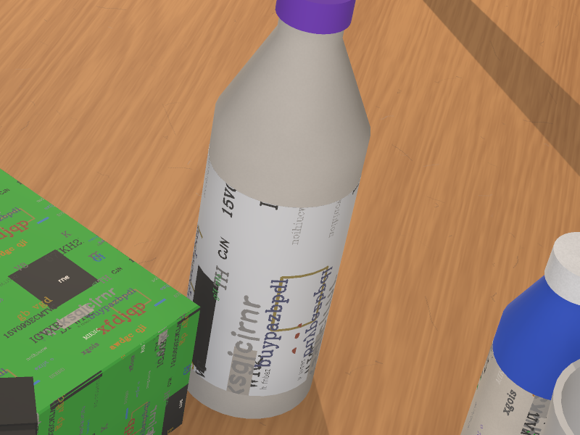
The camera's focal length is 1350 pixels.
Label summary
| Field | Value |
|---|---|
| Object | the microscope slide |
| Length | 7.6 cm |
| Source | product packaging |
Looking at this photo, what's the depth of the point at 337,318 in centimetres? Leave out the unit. 67.9
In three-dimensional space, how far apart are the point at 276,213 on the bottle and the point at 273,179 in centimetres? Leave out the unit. 1.7
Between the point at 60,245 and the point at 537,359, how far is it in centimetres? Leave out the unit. 20.6
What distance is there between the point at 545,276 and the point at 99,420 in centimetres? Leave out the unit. 18.7
